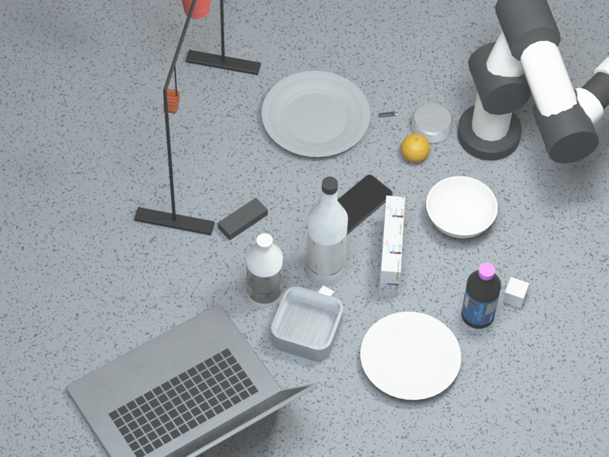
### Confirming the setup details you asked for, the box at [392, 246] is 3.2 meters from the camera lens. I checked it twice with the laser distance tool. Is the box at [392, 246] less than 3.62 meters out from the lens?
yes

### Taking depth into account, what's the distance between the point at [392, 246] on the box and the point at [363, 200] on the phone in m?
0.19 meters

